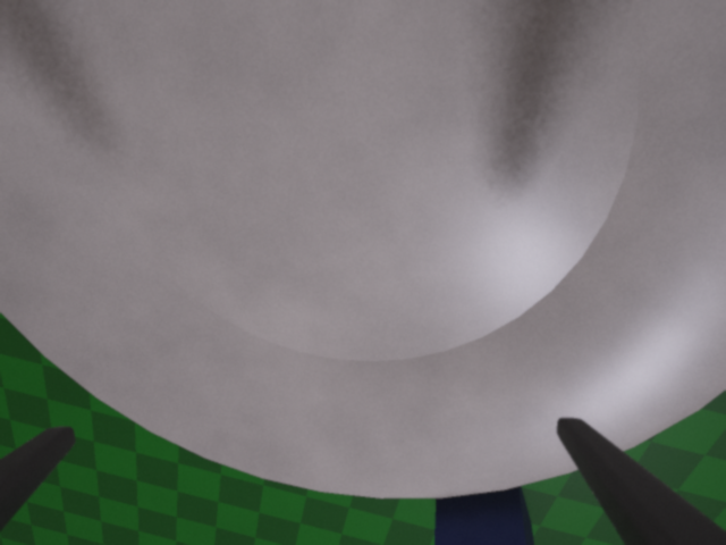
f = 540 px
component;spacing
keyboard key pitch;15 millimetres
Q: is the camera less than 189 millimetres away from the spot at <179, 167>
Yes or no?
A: Yes.
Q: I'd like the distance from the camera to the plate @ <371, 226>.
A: I'd estimate 163 millimetres.
